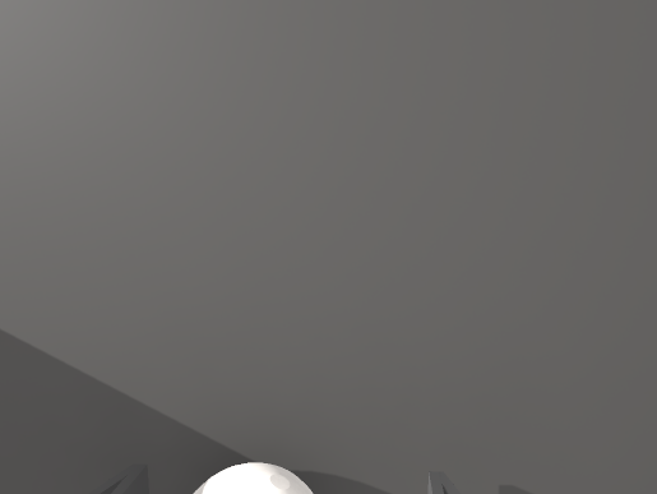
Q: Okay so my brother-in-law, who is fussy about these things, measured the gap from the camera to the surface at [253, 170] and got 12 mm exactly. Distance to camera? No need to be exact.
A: 12 mm can't be right. It looks like about 12 cm.
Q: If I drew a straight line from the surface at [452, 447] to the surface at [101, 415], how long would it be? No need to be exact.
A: Just about 8 cm.
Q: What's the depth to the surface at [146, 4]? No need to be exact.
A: Its depth is about 11 cm.
